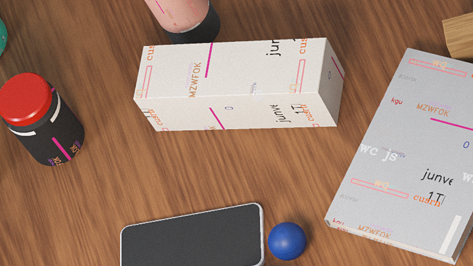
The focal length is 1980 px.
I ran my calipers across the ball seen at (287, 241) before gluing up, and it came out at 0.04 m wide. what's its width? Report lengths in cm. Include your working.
Real size ≈ 4.0 cm, as given
There's nothing to calculate: the width is 4.0 cm.
